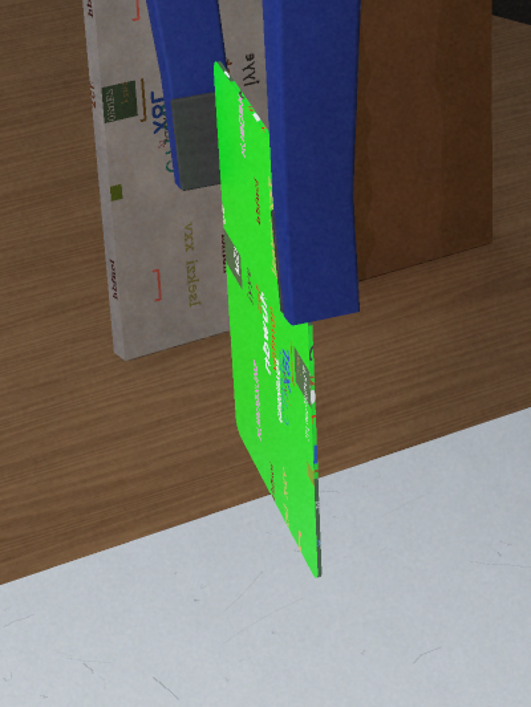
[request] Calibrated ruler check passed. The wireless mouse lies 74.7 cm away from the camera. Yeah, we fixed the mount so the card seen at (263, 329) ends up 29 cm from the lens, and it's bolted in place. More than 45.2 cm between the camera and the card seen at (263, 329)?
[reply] No.
